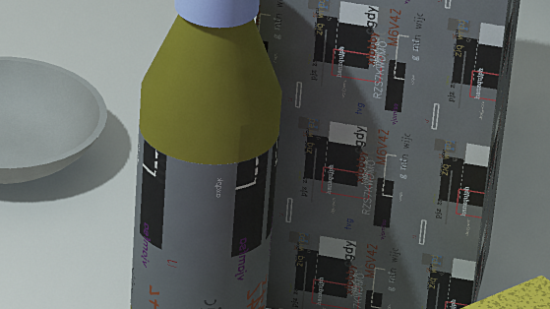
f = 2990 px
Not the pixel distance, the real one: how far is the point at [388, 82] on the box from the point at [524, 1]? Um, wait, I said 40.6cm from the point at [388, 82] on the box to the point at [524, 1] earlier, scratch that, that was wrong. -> Just about 29.5cm.
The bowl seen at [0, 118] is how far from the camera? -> Maybe 125.4cm.
